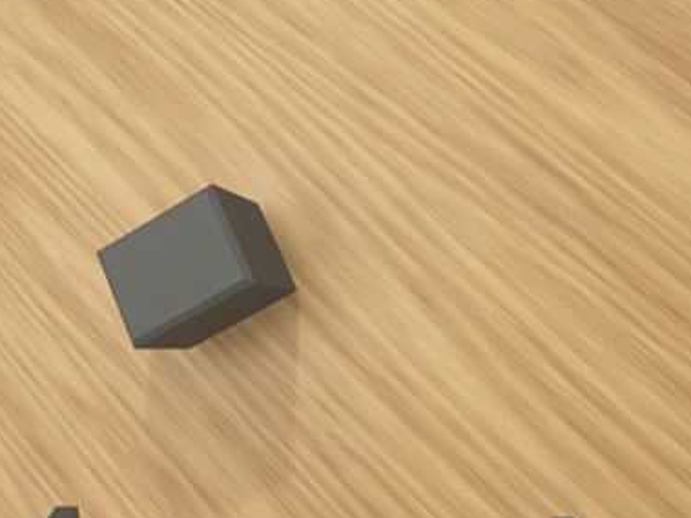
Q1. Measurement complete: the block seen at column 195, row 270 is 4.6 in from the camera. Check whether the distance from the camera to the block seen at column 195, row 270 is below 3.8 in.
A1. no

